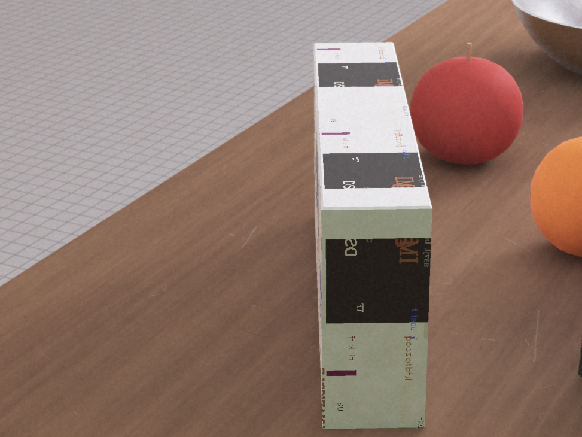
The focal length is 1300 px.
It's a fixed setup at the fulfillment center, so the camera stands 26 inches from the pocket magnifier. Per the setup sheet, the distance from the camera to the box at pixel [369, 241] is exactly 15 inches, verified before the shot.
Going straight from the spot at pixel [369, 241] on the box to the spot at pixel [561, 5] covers 17 inches.
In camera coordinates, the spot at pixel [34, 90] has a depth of 91 inches.
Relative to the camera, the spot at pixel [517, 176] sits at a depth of 23 inches.
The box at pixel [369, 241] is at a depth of 15 inches.
